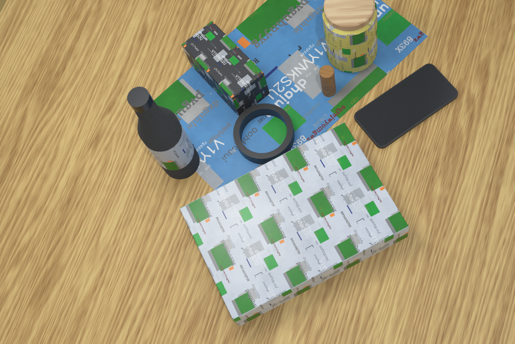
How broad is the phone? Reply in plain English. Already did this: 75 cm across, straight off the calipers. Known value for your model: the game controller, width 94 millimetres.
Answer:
75 cm can't be right. It looks like about 75 millimetres.
